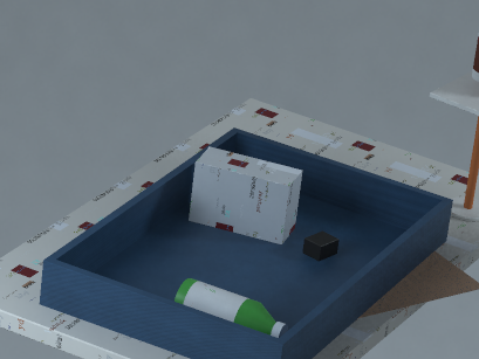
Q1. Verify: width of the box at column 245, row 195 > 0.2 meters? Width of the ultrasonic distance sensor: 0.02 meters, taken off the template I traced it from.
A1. no

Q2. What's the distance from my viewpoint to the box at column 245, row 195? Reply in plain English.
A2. 4.64 meters or so.

